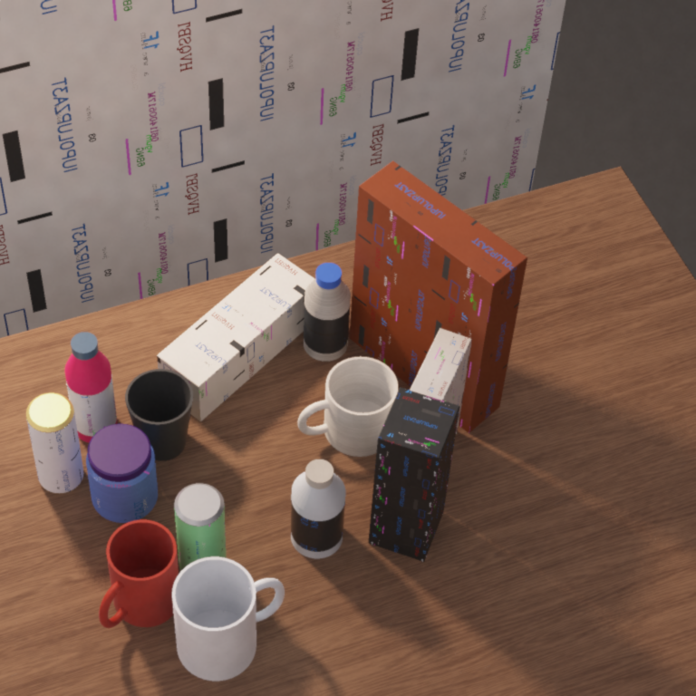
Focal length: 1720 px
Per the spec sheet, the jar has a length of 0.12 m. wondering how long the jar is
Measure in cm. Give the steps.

True size ≈ 12.0 cm, as given
Answer: 12.0 cm
